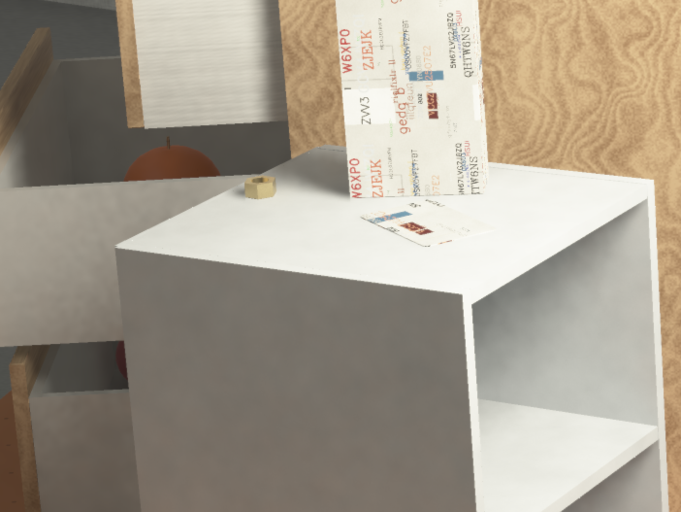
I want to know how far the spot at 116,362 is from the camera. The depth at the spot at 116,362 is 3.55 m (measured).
3.55 m
